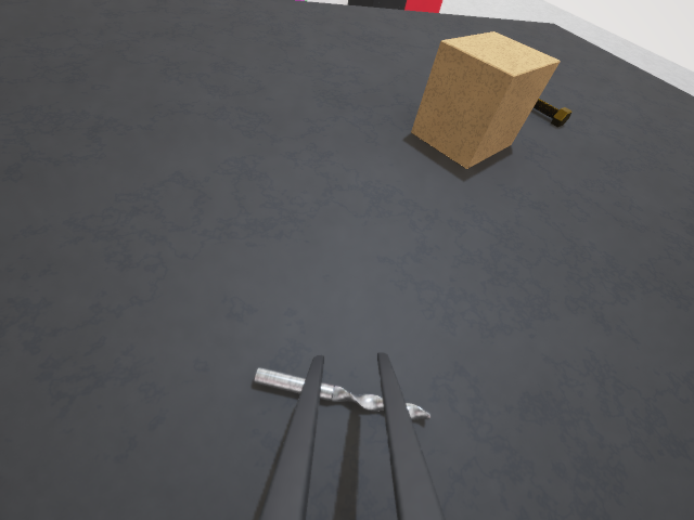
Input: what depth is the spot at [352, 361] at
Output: Roughly 17.8 cm
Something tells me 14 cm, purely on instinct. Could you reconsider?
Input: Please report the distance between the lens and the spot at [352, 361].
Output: Roughly 17.8 cm
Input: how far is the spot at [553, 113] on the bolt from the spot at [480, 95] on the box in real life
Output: Roughly 19.7 cm
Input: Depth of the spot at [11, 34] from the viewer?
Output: Roughly 34.4 cm
